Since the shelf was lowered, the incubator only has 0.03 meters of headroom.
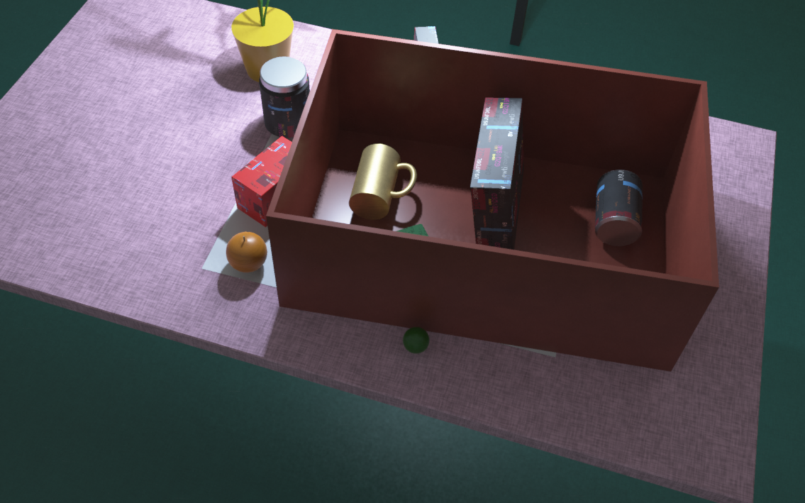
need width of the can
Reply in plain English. 0.07 meters, roughly.
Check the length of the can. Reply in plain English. 0.13 meters end to end.
